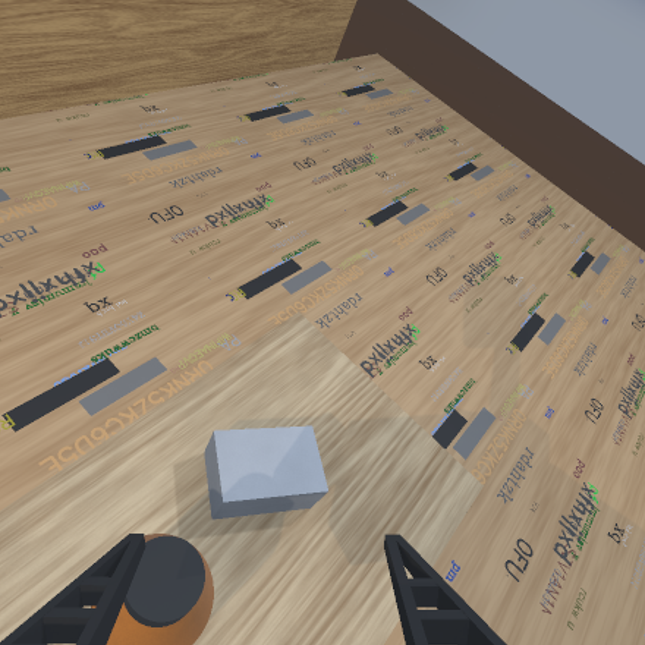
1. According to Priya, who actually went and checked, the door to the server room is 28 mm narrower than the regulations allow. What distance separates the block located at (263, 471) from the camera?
About 306 mm
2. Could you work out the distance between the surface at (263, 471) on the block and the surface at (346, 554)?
About 84 mm
